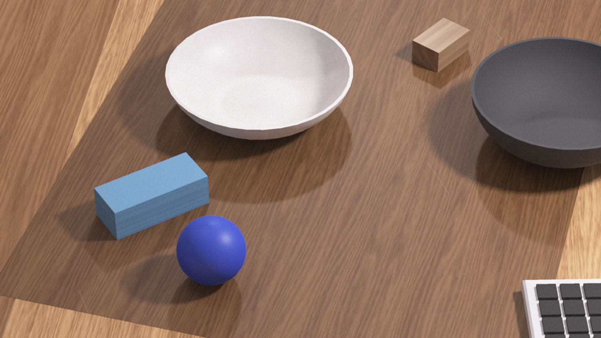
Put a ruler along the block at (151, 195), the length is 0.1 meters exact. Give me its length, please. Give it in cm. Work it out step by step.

Actual span ~ 10.0 cm (as stated)
Answer: 10.0 cm
